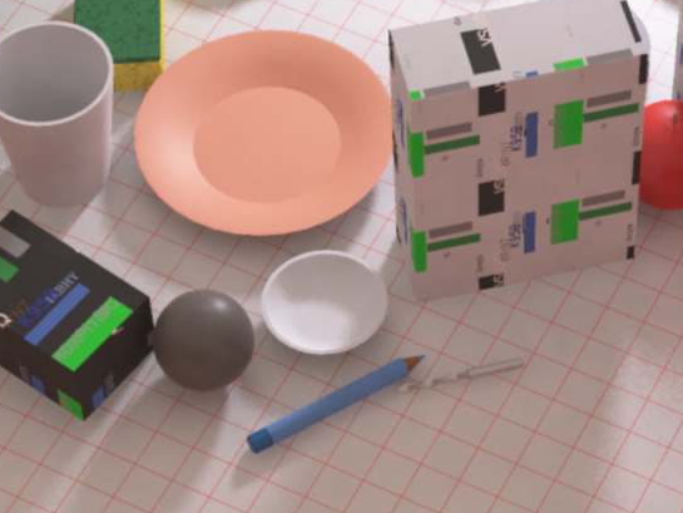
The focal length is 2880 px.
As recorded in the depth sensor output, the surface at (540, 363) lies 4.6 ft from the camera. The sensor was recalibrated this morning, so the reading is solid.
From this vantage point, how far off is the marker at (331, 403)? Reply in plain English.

4.5 ft.

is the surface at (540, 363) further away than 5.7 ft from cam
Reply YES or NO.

NO.

